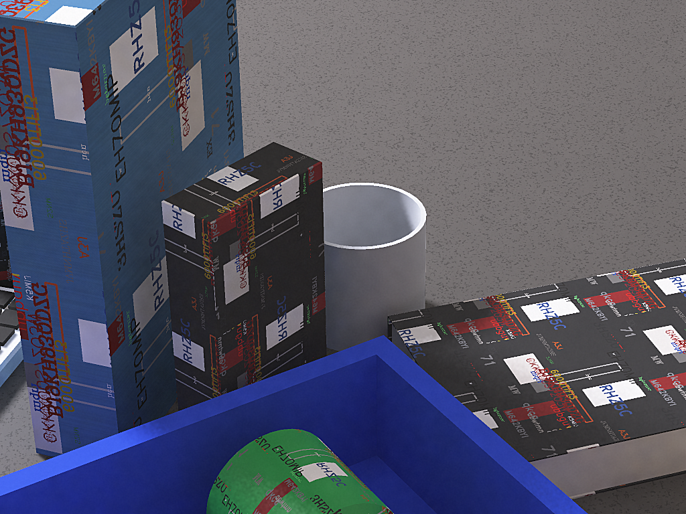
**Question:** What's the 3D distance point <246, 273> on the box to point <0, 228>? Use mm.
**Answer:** 268

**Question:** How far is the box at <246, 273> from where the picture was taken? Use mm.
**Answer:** 929

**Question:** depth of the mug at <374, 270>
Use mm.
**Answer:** 1063

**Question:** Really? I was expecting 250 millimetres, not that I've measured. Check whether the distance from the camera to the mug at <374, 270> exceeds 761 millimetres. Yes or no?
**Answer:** Yes.

